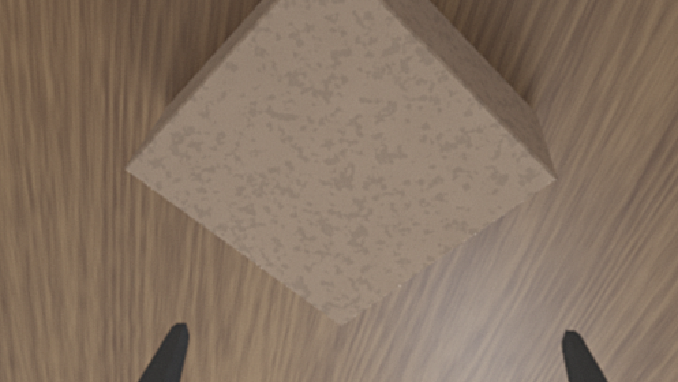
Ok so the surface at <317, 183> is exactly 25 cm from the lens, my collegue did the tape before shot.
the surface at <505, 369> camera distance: 37.9 cm
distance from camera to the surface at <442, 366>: 38.3 cm
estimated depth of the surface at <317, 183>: 25 cm
